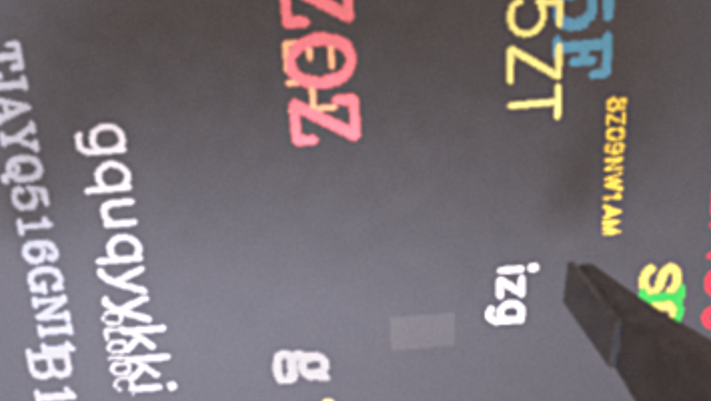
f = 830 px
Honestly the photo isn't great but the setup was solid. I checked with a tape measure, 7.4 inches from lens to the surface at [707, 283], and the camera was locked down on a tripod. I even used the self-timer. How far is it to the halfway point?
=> 3.7 inches
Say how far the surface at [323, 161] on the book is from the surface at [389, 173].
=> 0.6 inches
